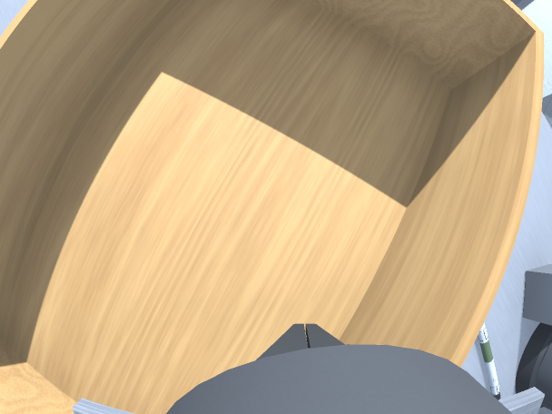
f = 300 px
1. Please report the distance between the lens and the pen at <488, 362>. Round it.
15 cm.
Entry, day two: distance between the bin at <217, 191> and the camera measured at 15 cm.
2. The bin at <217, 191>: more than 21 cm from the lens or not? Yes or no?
No.
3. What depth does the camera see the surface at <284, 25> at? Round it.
16 cm.
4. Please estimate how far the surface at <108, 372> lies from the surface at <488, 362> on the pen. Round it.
25 cm.
